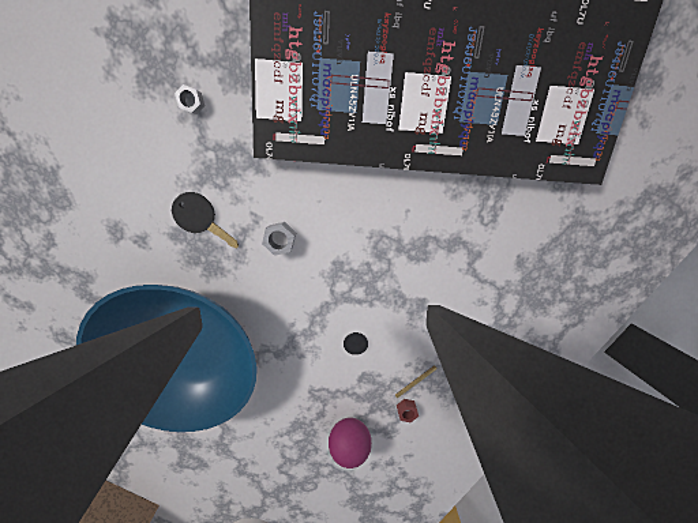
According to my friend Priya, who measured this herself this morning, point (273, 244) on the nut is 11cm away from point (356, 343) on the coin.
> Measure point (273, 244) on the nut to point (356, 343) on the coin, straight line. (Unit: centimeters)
Straight line: 11 cm.
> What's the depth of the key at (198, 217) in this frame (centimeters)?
Depth: 21.7 cm.
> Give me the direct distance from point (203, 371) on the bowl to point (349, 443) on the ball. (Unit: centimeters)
I get 14 cm.
